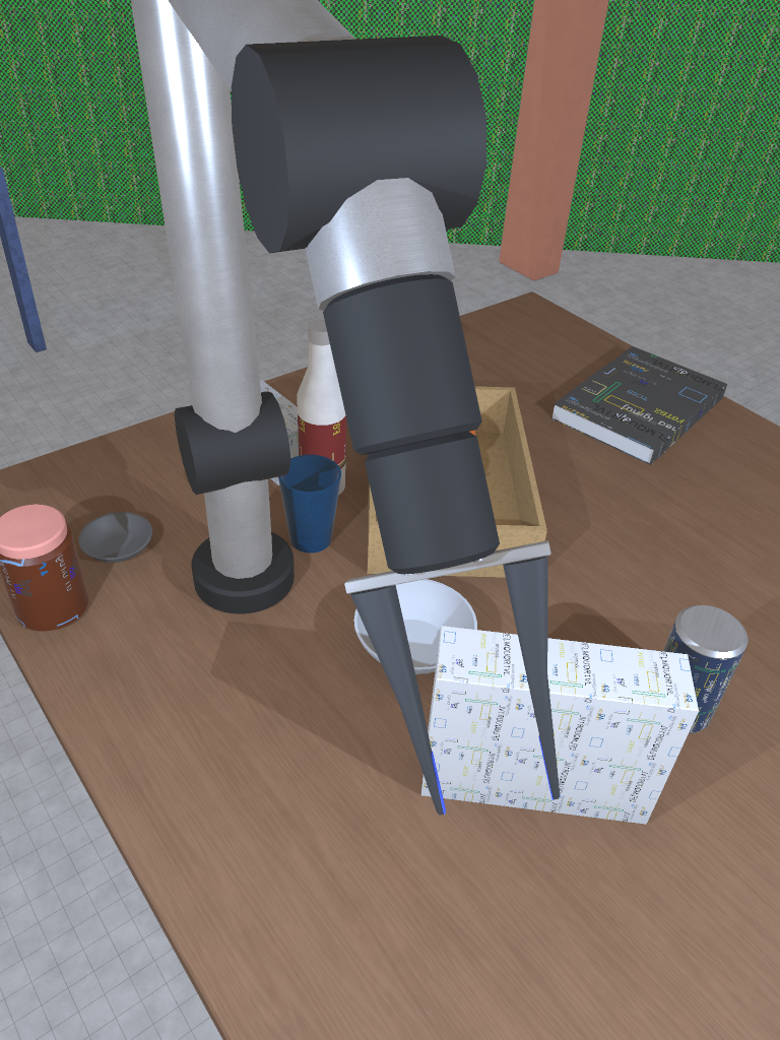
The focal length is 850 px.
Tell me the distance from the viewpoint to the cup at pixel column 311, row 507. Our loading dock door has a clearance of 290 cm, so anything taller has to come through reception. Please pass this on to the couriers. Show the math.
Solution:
Real size ≈ 11.4 cm
Opposite edges: (299, 550), (313, 455)
Apparent size = sqrt((313 - 299)^2 + (550 - 455)^2) = 96 px
Depth = focal length * real size / apparent size = 850 * 11.4 / 96 = 100.9 cm
